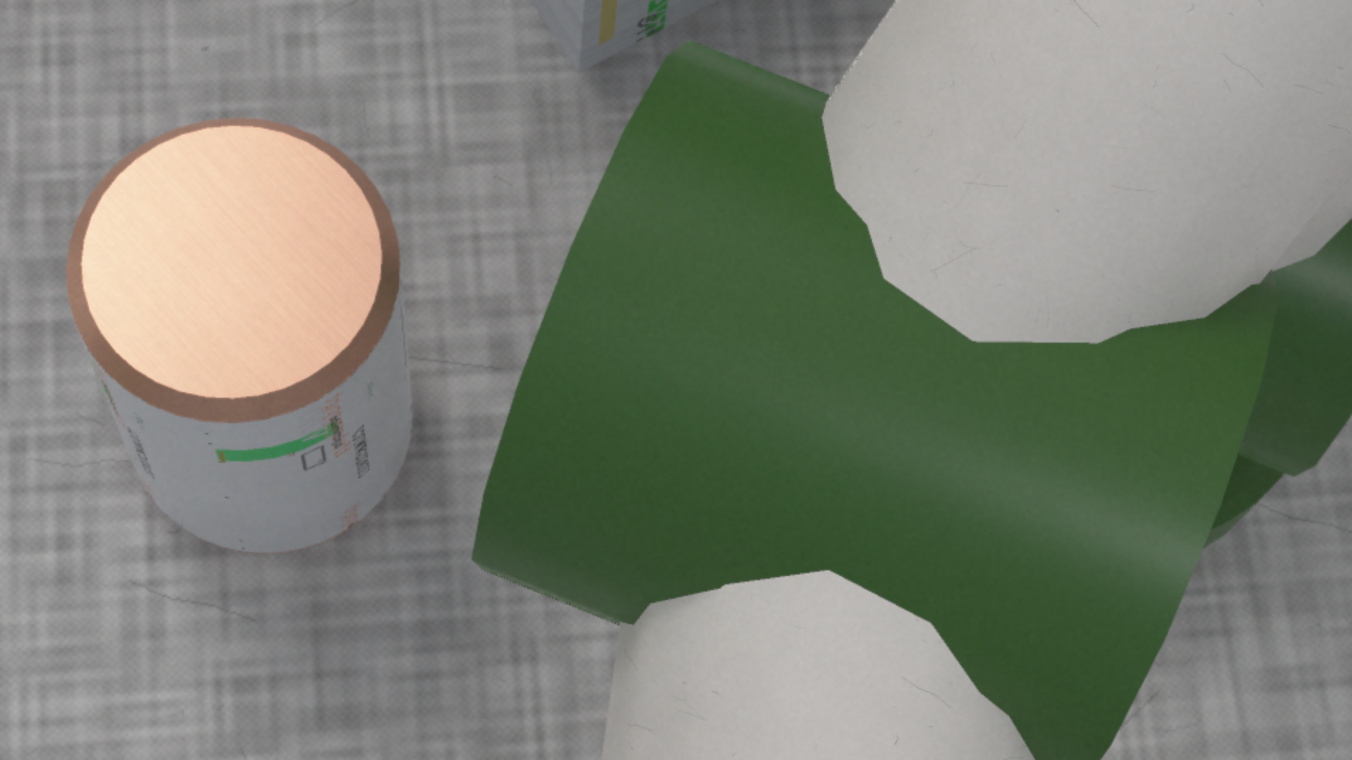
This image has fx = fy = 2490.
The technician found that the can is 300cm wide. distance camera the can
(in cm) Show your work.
300cm can't be right, so I'll go by the picture.
Actual size ≈ 7.0 cm
Edges: (86, 352), (404, 320)
Size in the image = √((404 - 86)² + (352 - 320)²) = 320 px
Distance = focal length · actual size / size in the image = 2490 · 7.0 / 320 = 54.5 cm
